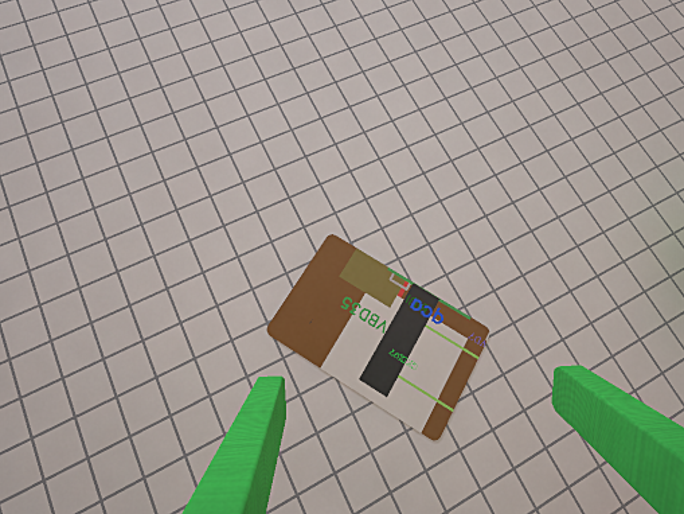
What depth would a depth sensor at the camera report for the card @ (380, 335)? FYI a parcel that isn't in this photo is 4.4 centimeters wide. ~15.6 centimeters
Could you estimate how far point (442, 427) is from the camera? ~14.8 centimeters
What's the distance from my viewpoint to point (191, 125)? ~17.7 centimeters
